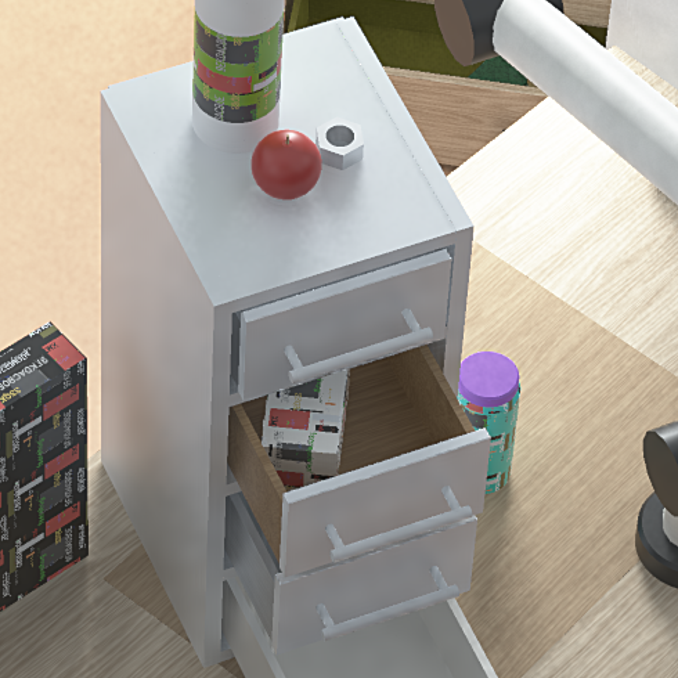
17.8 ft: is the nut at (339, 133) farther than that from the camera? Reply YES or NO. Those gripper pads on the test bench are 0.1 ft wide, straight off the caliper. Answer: NO
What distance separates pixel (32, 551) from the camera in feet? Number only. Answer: 13.9
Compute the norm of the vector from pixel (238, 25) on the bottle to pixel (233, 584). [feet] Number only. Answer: 2
